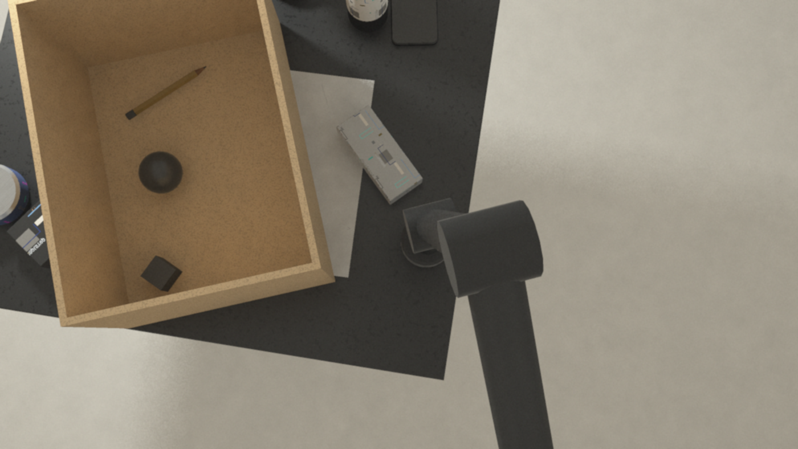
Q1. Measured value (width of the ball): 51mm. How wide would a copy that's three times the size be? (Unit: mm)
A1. 153

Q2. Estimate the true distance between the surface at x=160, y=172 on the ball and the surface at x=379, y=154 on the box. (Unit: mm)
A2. 265

